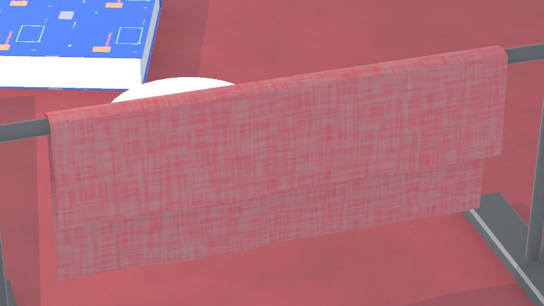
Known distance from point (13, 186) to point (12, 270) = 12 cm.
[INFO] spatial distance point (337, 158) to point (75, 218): 18 cm
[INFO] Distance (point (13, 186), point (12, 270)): 12 cm
